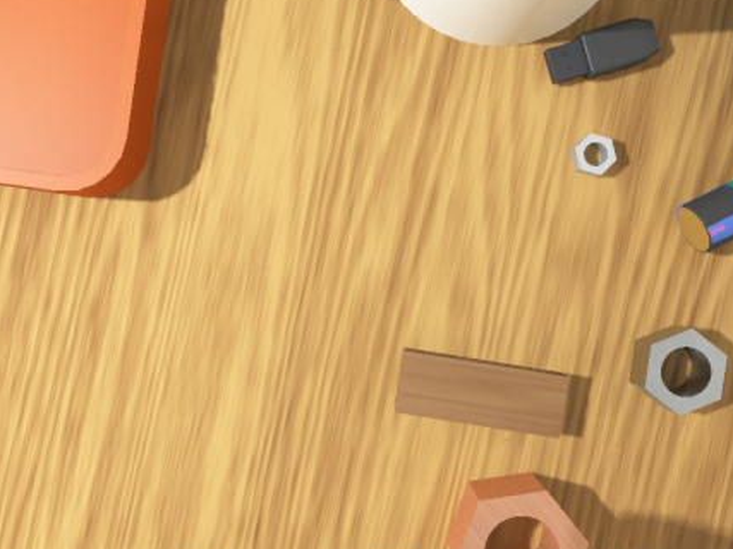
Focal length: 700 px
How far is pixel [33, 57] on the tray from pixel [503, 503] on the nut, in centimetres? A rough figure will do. 22 cm.
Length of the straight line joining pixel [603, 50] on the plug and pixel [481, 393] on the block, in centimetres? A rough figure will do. 12 cm.
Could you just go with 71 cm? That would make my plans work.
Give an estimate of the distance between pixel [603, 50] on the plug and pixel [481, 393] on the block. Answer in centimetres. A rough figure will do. 12 cm.
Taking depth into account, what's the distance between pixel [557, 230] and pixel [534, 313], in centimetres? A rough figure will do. 3 cm.
